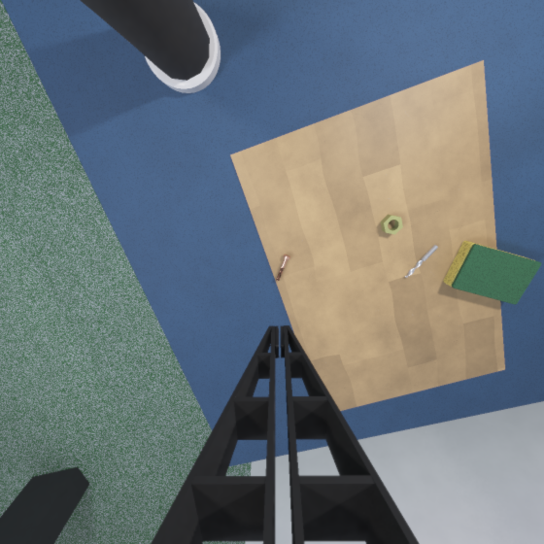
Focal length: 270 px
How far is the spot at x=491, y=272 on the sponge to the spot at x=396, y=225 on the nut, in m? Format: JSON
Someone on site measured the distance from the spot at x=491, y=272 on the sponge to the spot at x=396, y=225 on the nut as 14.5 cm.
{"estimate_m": 0.145}
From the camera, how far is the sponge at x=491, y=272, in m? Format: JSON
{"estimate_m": 0.376}
